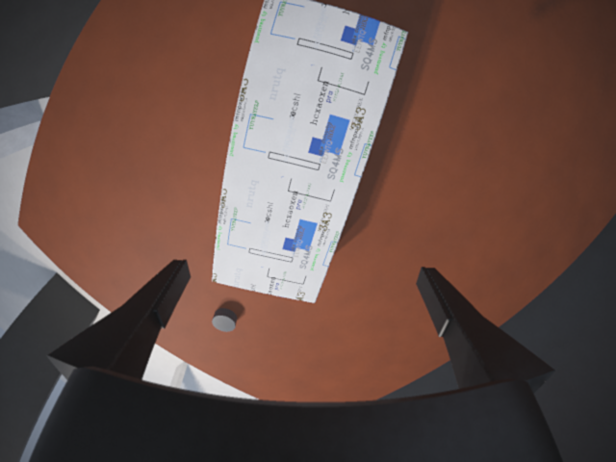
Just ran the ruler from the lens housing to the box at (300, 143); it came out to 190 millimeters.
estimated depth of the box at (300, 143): 190 millimeters
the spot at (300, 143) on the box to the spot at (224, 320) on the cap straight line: 241 millimeters
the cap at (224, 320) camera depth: 326 millimeters
